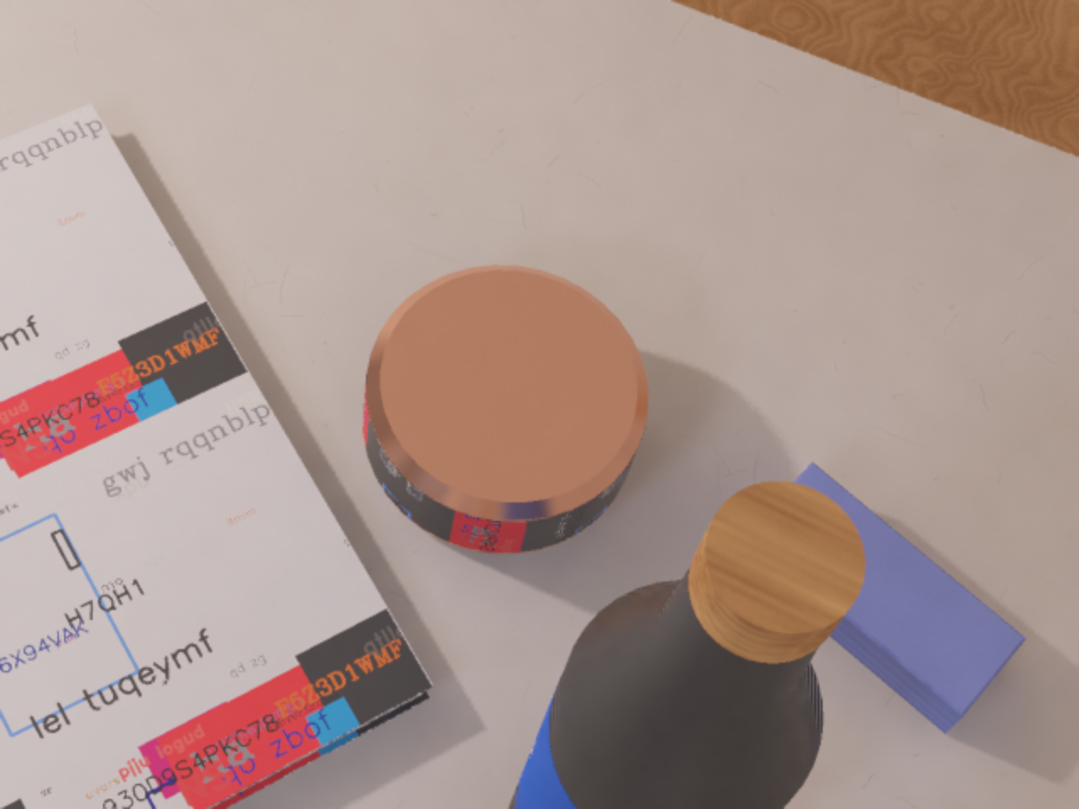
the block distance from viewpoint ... 59.5 cm
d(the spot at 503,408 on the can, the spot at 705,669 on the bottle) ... 21.2 cm
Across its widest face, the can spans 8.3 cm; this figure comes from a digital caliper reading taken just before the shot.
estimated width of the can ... 8.3 cm
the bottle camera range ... 39 cm
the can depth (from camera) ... 59.1 cm
